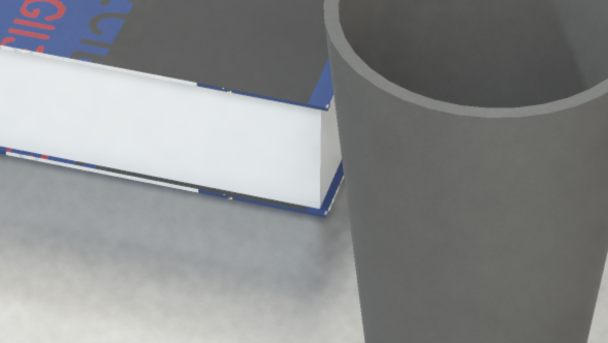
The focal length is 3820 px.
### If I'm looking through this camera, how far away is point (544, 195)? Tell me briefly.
Point (544, 195) sits 30.5 inches from the camera.

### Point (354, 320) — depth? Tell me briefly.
The distance between the lens and point (354, 320) is 33.4 inches.

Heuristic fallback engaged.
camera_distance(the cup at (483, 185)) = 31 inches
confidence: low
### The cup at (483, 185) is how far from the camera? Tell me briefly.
Measured from the camera, the cup at (483, 185) is 30.3 inches away.

